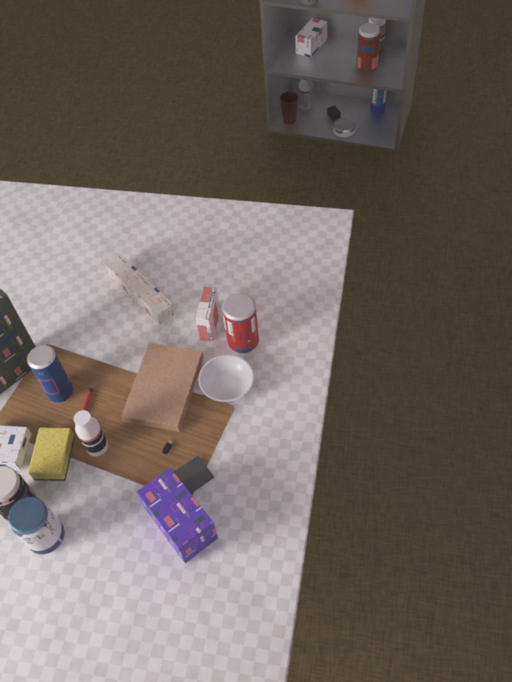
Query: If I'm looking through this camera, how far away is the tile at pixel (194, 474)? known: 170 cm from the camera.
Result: 170 cm
